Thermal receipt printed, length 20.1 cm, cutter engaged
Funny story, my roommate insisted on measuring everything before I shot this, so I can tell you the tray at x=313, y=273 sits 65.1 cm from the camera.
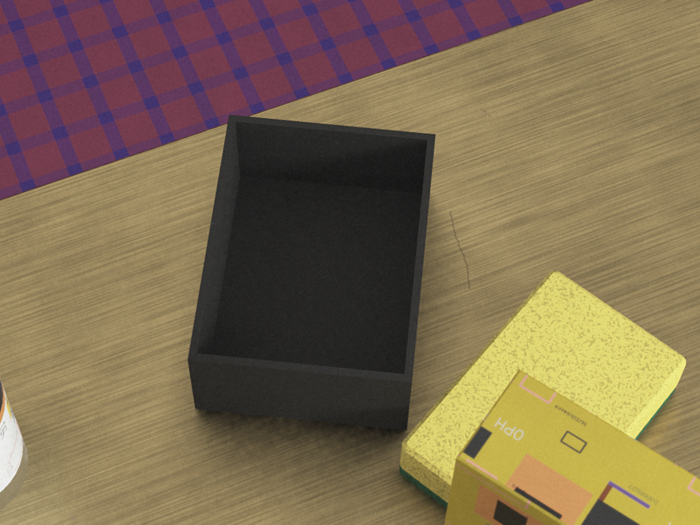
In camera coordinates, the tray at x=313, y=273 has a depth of 65.1 cm.
